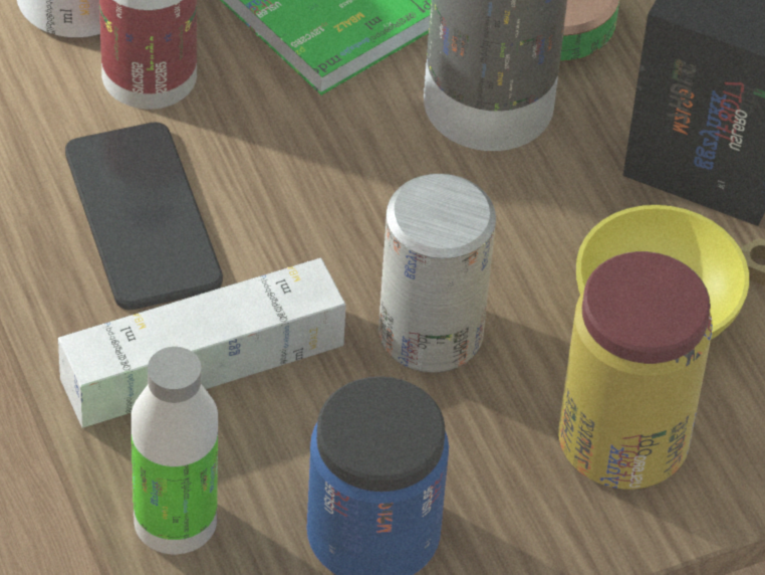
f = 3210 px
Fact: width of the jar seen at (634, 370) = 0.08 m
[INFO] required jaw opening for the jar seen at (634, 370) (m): 0.08
